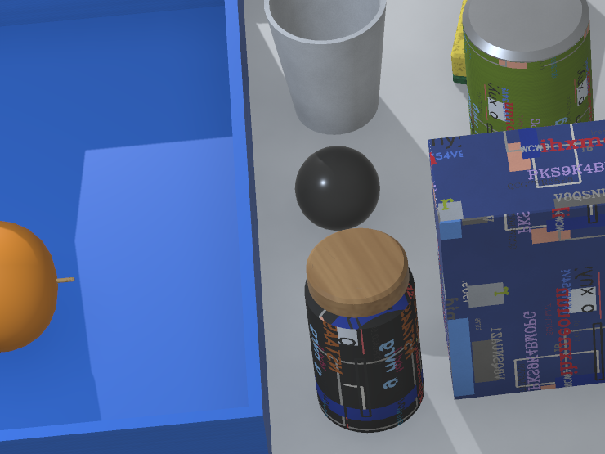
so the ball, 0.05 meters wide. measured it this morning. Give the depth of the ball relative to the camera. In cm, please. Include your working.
Actual size ≈ 5.0 cm (from the question)
Edges: (307, 158), (367, 218)
Apparent size = √((367 - 307)² + (218 - 158)²) = 85 px
Focal length ≈ 4060 px
Distance from the camera = focal length × actual size / apparent size = 4060 × 5.0 / 85 = 238.8 cm
